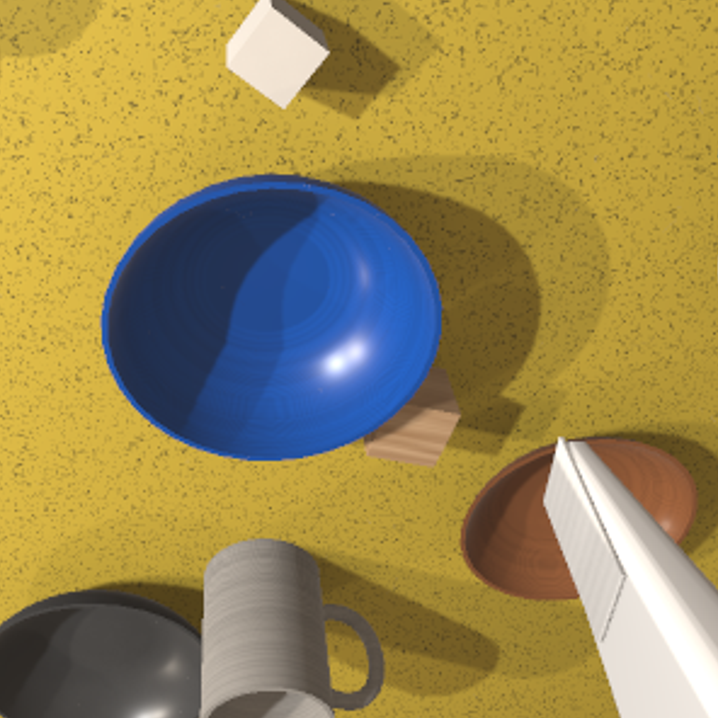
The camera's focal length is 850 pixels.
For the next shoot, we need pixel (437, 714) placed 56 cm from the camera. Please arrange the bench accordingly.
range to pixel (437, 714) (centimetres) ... 70.3
